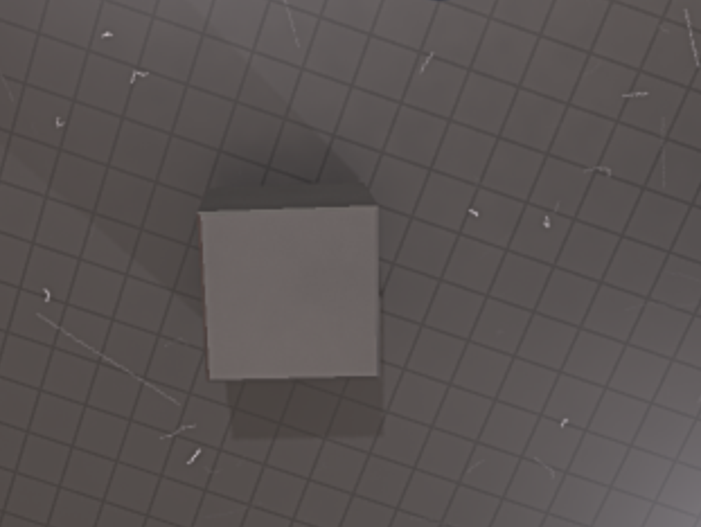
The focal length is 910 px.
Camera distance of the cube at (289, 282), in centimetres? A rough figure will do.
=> 31 cm.
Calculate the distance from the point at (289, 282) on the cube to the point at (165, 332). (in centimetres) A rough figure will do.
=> 9 cm.
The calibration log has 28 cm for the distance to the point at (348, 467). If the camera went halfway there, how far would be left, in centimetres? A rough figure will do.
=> 14 cm.
